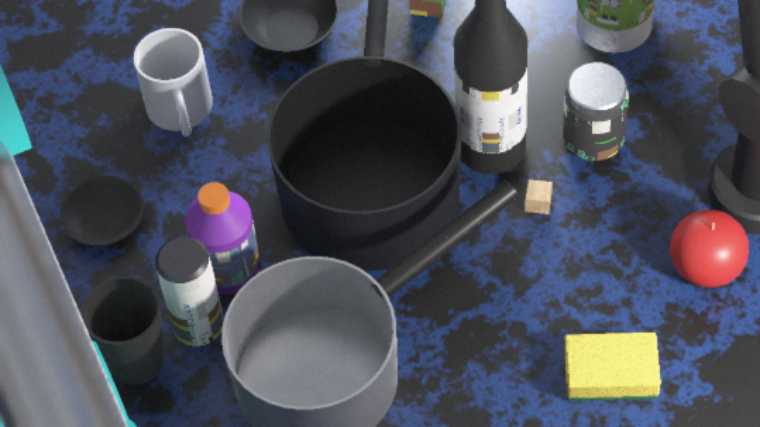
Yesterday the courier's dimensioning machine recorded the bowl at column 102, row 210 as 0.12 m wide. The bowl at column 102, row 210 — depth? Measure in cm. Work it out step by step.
True span ≈ 12.0 cm (from the question)
Edges: (61, 210), (143, 210)
Span in pixels = 143 - 61 = 82 px
Focal length ≈ 1910 px
Depth = focal length × true span / span in pixels = 1910 × 12.0 / 82 = 279.5 cm
